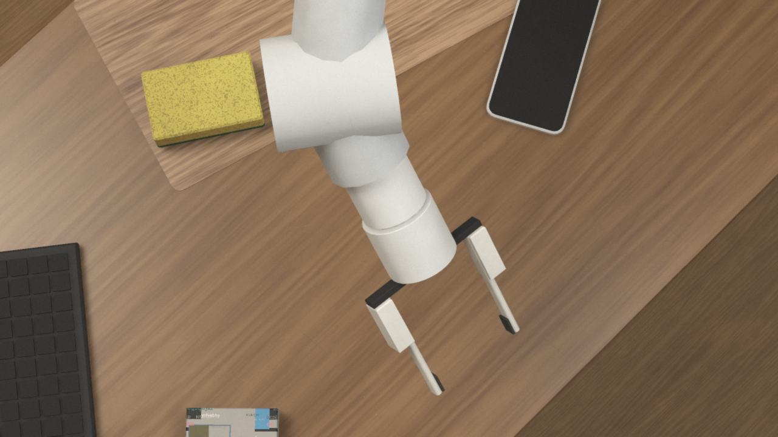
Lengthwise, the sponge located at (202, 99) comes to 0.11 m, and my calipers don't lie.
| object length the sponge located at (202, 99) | 0.11 m |
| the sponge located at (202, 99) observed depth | 1.67 m |
